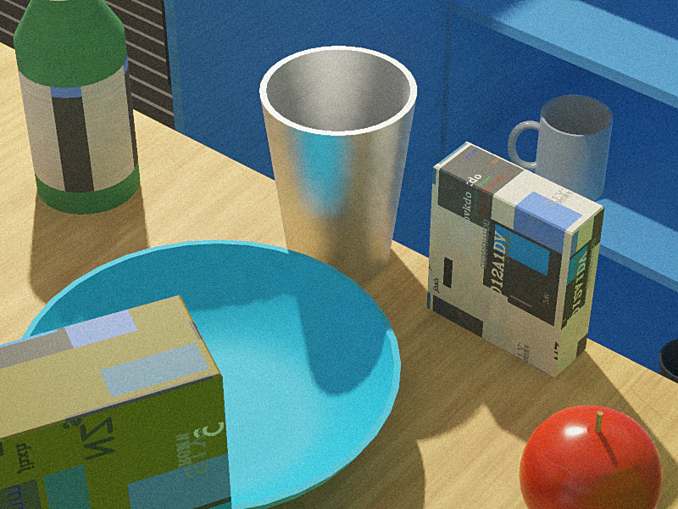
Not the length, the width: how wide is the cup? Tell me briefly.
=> Roughly 65mm.
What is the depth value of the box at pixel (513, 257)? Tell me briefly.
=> 725mm.
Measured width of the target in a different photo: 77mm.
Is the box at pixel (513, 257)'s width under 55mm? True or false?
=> false
